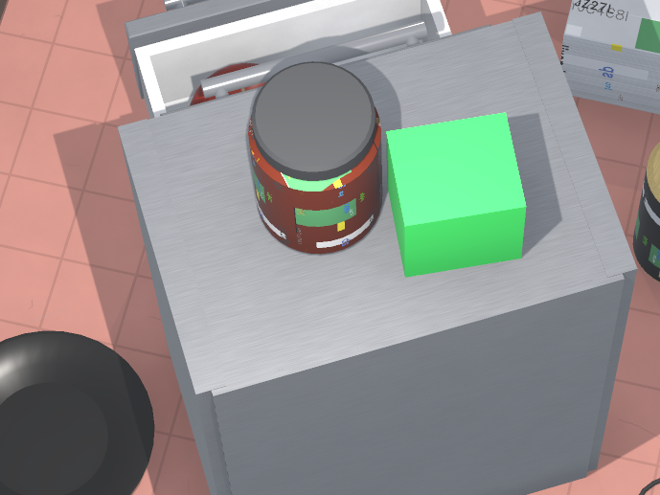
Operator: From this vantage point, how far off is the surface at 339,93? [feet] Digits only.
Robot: 4.5
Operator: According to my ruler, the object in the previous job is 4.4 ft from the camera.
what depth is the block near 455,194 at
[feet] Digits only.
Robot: 4.5
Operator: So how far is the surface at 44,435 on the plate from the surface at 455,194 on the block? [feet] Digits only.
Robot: 1.6
